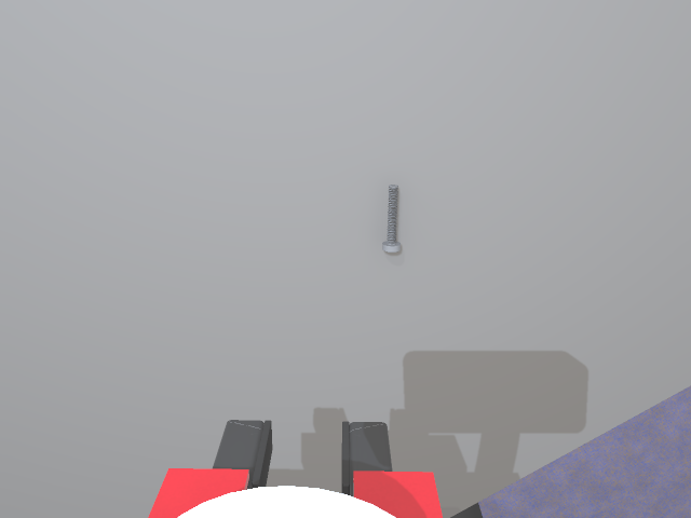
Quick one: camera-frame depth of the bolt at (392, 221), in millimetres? 268 millimetres
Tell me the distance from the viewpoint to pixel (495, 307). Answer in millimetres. 291 millimetres
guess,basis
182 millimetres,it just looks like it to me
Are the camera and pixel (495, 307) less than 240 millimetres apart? No
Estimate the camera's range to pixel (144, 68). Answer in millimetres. 251 millimetres
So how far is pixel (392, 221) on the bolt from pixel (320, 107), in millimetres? 66 millimetres
